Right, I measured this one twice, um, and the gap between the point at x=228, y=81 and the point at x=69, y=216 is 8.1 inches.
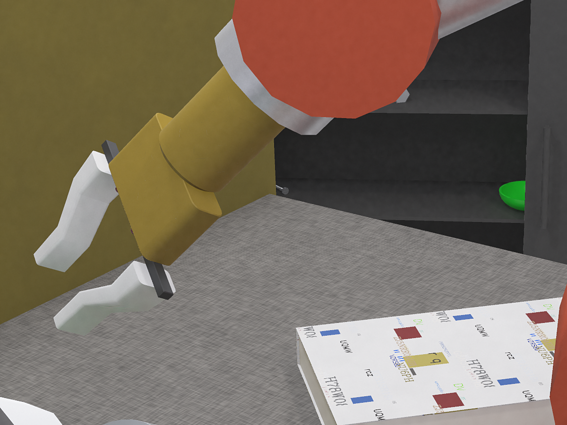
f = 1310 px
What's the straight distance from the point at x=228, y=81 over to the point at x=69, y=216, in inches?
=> 8.1 inches
